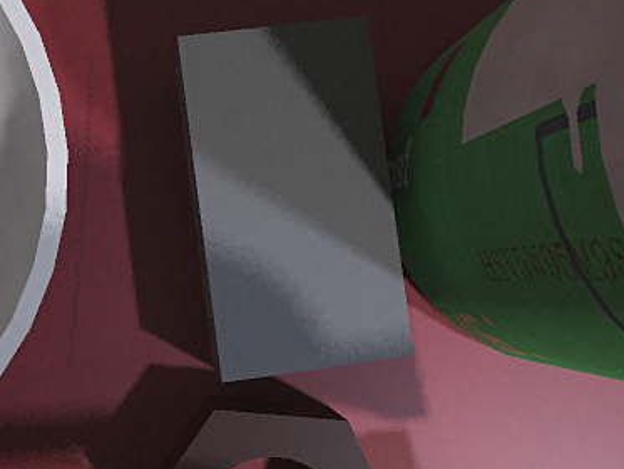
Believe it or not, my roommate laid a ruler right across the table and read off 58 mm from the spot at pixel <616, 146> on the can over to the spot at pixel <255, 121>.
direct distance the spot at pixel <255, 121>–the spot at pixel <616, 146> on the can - 58 mm
